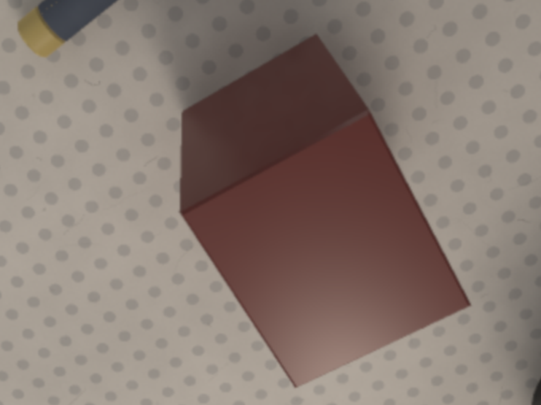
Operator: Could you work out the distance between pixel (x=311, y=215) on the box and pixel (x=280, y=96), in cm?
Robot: 4.7 cm.
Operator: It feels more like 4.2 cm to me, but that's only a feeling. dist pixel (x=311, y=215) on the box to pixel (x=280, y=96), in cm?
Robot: 4.7 cm.
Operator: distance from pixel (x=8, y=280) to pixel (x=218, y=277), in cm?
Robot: 7.8 cm.
